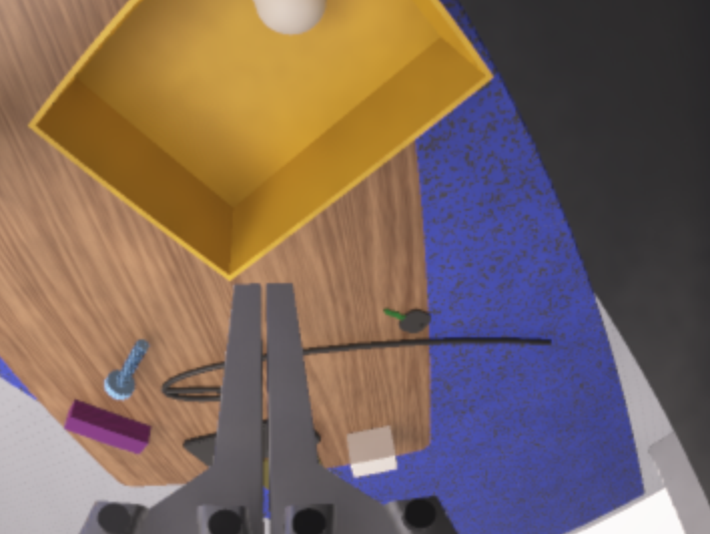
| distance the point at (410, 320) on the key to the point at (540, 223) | 137 mm |
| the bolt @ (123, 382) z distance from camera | 424 mm |
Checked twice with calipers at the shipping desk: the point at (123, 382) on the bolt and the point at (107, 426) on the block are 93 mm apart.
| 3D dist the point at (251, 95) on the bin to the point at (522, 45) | 564 mm |
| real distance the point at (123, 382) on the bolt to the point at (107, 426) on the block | 93 mm |
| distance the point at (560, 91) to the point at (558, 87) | 7 mm |
